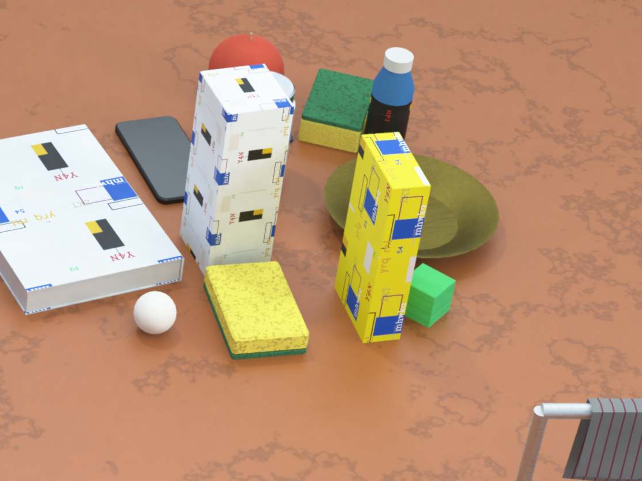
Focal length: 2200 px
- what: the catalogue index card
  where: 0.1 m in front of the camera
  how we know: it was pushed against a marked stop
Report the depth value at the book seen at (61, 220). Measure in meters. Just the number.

2.13

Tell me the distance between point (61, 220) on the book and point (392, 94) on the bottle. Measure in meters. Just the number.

0.38

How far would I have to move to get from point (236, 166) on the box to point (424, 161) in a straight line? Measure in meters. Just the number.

0.31

